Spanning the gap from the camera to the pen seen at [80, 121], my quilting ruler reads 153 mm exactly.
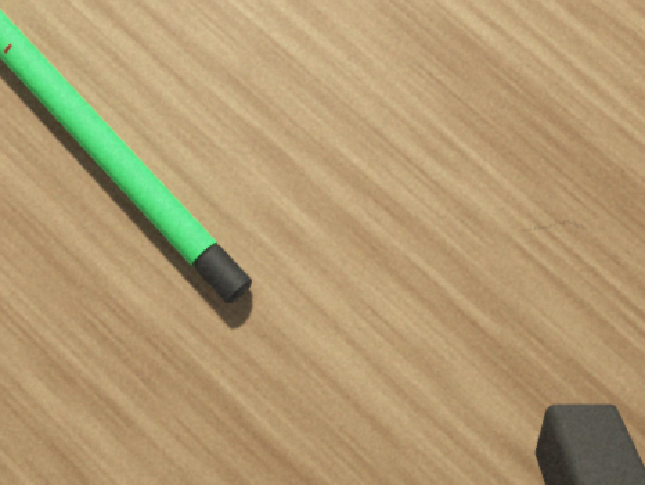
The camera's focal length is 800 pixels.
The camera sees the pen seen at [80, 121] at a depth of 153 mm.
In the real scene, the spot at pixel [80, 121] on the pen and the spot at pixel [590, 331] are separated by 107 mm, point to point.
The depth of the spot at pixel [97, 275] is 154 mm.
